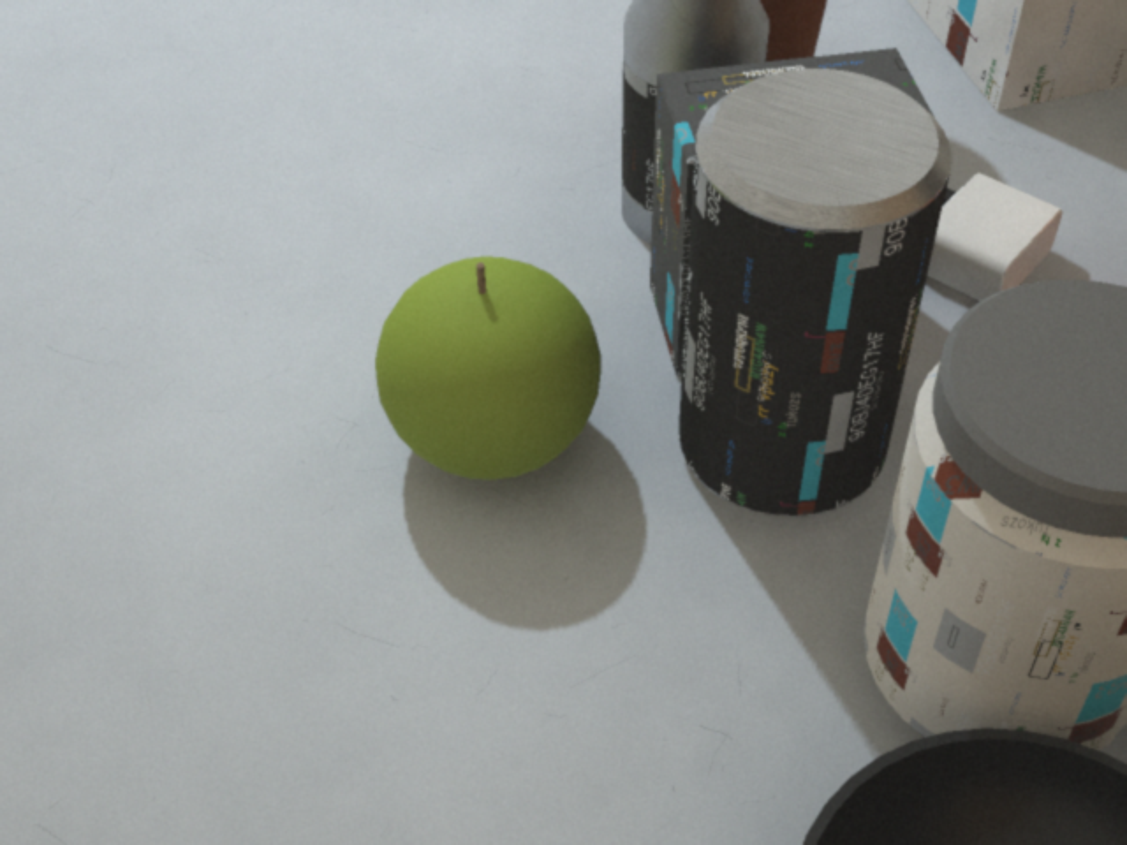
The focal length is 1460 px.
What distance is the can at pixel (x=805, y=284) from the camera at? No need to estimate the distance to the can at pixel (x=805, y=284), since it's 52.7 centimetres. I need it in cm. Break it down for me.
Depth = 52.7 cm (your figure)
Answer: 52.7 cm
